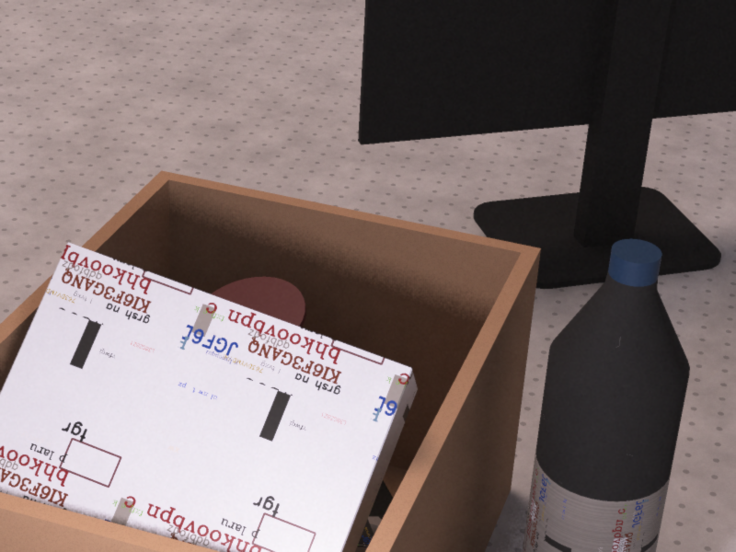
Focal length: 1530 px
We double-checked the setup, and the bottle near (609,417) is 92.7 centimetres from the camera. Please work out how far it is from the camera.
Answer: 92.7 centimetres
